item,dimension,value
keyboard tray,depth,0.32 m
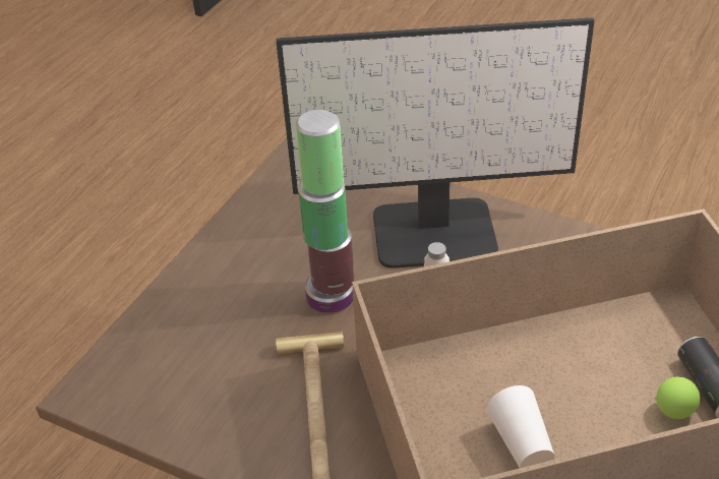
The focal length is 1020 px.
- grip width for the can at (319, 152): 0.06 m
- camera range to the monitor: 1.72 m
